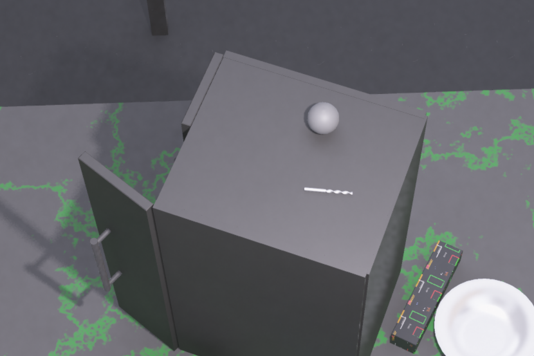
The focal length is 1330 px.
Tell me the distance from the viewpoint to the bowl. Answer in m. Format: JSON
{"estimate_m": 2.19}
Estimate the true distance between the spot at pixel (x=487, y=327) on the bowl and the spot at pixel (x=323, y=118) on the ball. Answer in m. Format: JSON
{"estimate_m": 0.61}
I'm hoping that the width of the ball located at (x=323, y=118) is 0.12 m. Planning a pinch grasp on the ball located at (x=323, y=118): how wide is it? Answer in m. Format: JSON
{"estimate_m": 0.04}
